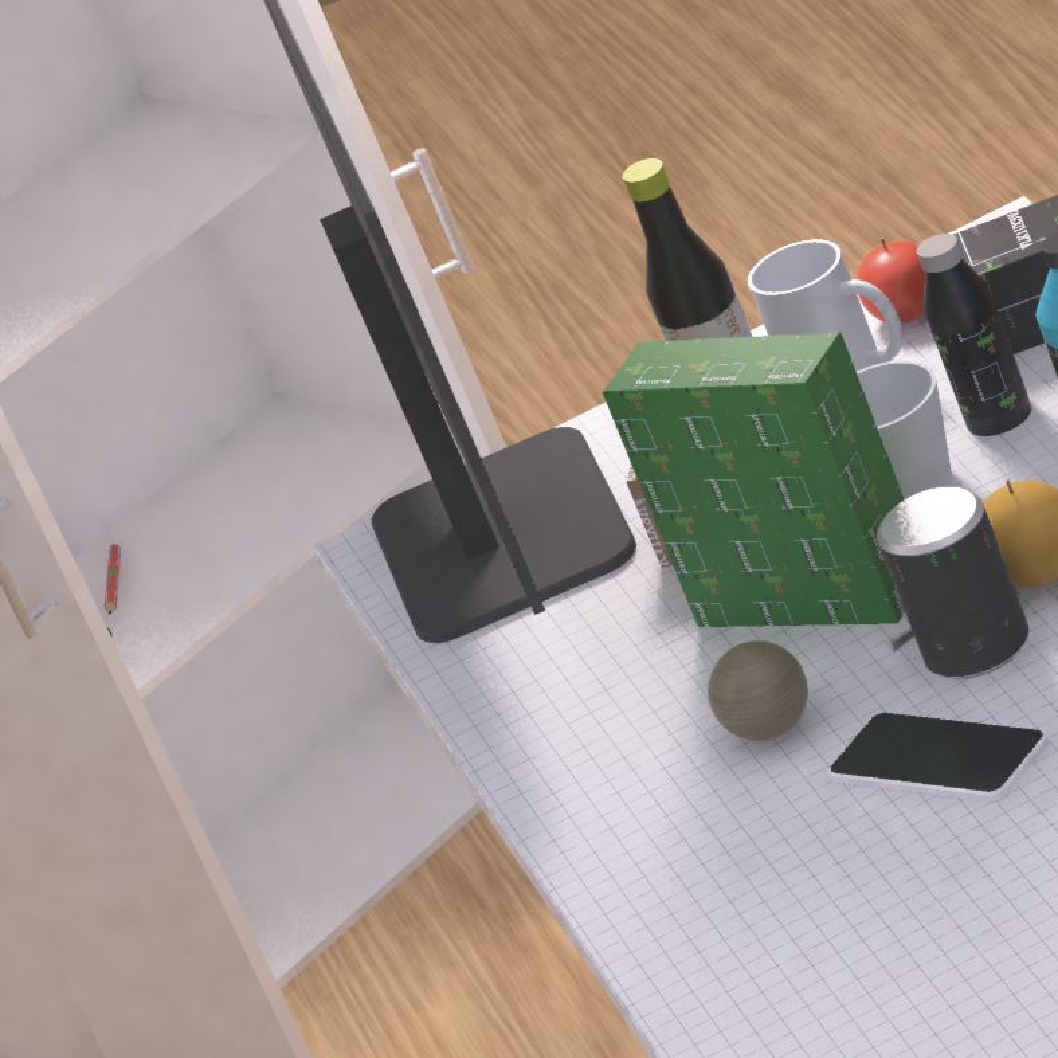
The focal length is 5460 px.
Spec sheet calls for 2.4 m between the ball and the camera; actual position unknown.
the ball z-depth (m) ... 3.6
